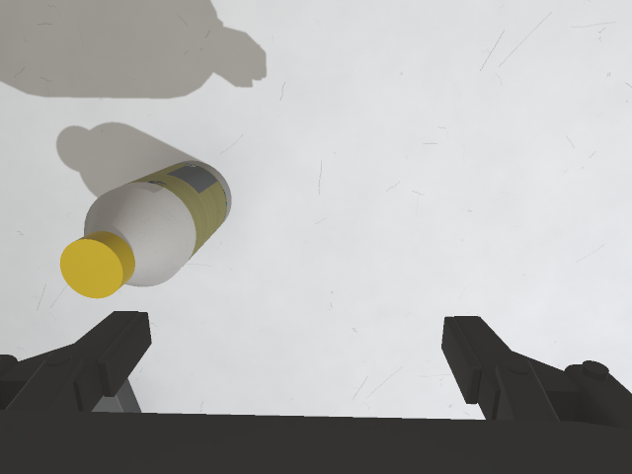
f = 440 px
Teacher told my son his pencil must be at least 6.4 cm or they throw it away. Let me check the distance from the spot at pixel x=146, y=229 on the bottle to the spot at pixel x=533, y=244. That's roughly 28.7 cm.
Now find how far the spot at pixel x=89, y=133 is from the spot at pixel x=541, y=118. ~34.1 cm
